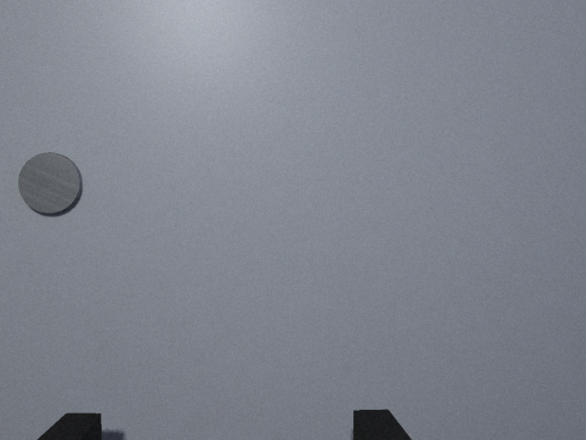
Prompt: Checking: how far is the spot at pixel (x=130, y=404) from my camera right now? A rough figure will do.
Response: About 6 in

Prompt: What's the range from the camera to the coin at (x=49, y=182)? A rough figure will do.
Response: About 6 in

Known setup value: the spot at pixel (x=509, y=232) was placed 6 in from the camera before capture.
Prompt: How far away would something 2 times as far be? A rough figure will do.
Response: 12 in

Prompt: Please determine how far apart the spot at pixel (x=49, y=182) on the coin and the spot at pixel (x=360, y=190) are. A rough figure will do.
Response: About 4 in

